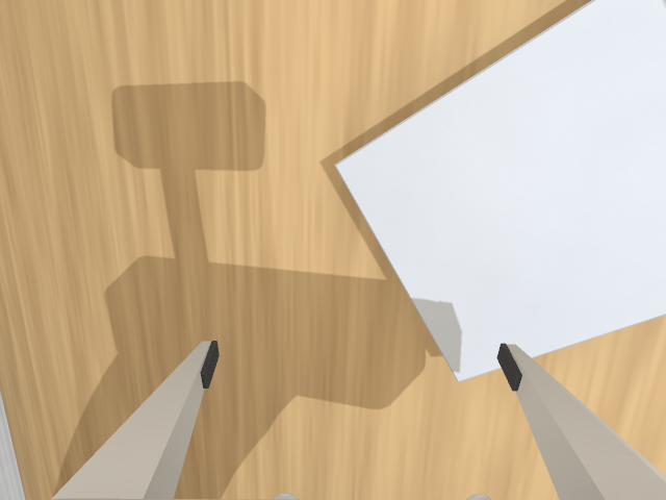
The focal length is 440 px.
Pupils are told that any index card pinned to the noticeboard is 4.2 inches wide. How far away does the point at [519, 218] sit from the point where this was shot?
6.3 inches.
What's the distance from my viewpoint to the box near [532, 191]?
It's roughly 6.2 inches from the lens.
